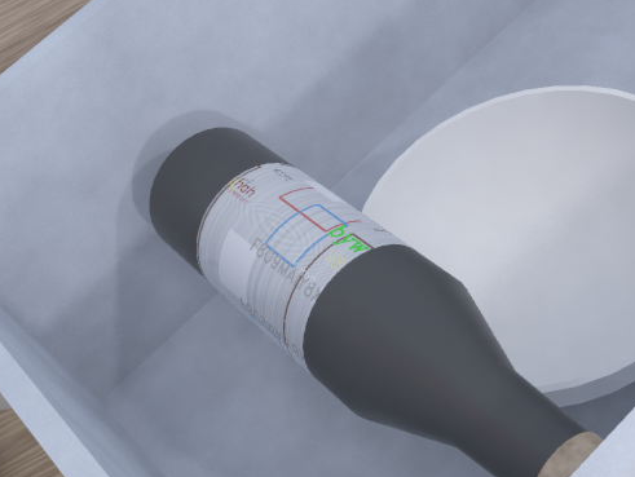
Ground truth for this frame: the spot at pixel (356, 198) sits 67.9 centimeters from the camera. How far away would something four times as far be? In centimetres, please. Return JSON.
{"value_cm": 271.6}

